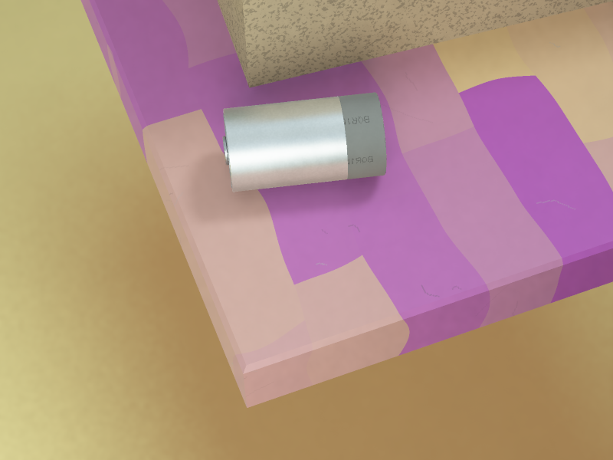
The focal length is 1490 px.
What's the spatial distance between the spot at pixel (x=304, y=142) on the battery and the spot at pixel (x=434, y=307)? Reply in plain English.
The vector from the spot at pixel (x=304, y=142) on the battery to the spot at pixel (x=434, y=307) has a length of 3 inches.

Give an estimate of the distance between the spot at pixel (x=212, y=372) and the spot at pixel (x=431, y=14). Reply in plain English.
A string stretched from the spot at pixel (x=212, y=372) to the spot at pixel (x=431, y=14) would measure 33 inches.

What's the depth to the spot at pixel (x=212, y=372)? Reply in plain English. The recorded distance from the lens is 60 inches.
The camera is separated from the spot at pixel (x=212, y=372) by 60 inches.

